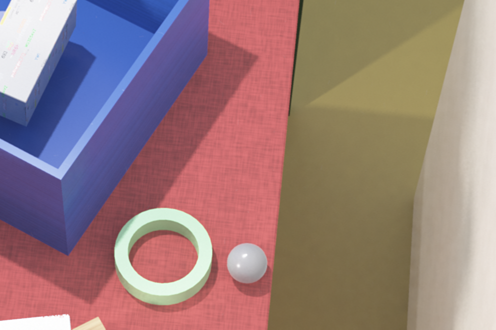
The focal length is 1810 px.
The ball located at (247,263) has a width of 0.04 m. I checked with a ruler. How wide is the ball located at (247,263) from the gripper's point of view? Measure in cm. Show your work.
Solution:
True span ≈ 4.0 cm (your figure)
There's nothing to calculate: the width is 4.0 cm.
